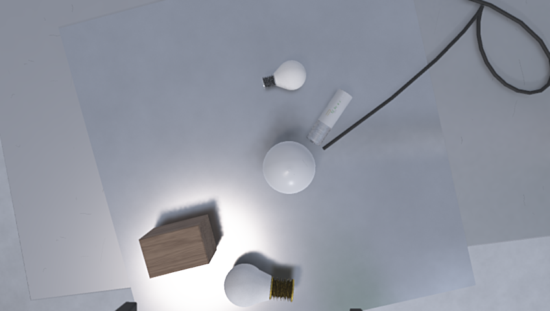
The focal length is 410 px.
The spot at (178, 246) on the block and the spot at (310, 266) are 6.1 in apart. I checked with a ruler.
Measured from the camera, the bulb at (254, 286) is 17.3 in away.
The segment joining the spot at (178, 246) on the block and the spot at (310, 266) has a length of 6.1 in.
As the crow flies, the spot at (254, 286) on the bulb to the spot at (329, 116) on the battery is 7.9 in.
